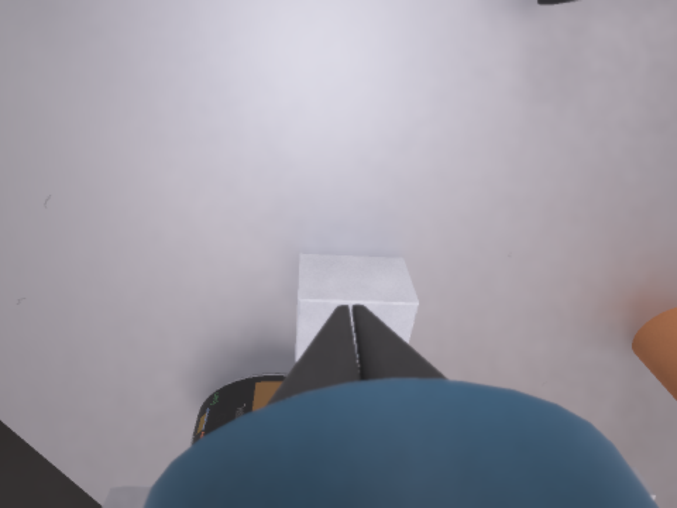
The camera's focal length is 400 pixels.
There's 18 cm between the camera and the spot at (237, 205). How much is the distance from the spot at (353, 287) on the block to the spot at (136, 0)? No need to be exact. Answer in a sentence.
The segment joining the spot at (353, 287) on the block and the spot at (136, 0) has a length of 13 cm.
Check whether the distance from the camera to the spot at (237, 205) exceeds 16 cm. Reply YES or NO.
YES.
